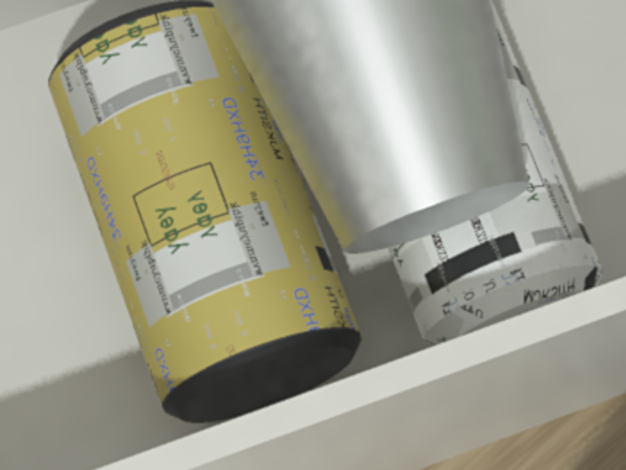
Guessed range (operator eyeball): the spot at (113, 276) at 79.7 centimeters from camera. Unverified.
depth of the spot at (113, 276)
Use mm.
It's 861 mm away.

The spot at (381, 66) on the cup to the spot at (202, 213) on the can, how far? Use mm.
87 mm or so.

